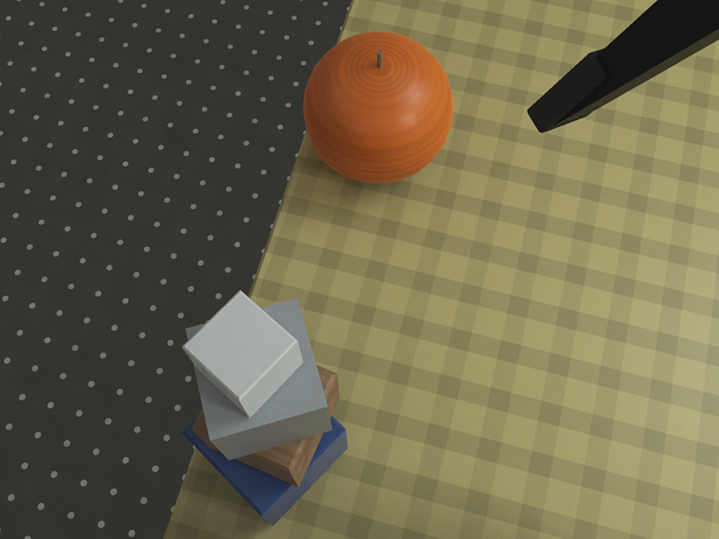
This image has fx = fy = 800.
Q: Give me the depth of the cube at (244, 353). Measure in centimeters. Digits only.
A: 23.5
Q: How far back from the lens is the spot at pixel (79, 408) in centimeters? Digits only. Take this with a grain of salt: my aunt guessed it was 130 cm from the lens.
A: 120.3
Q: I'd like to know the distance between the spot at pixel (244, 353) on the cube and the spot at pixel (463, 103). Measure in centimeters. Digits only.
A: 26.1
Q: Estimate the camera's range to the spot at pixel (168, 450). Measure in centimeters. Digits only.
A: 117.9
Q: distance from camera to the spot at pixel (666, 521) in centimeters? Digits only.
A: 36.2
